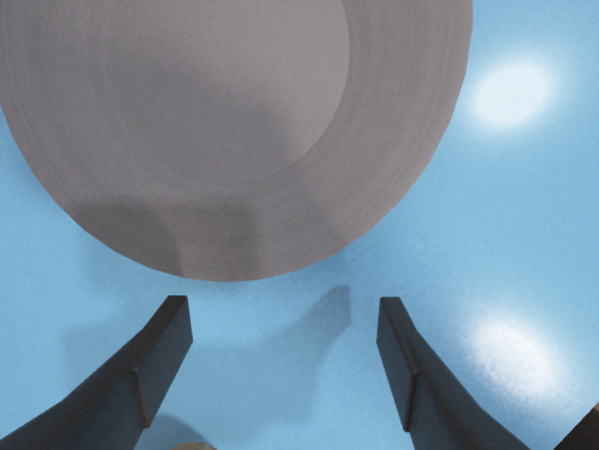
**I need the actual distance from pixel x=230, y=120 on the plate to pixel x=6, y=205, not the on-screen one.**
roughly 122 mm

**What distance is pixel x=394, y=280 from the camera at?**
roughly 140 mm

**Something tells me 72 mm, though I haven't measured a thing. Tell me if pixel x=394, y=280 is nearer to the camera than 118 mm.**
no

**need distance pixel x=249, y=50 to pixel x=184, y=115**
roughly 38 mm

